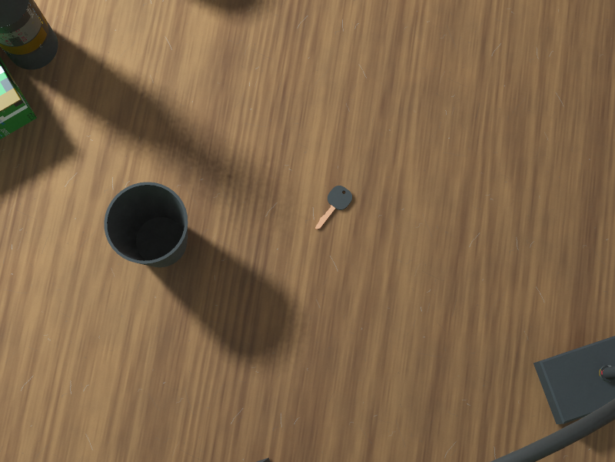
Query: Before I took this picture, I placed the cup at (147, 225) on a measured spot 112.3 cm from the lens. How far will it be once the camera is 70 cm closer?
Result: 42.3 cm.
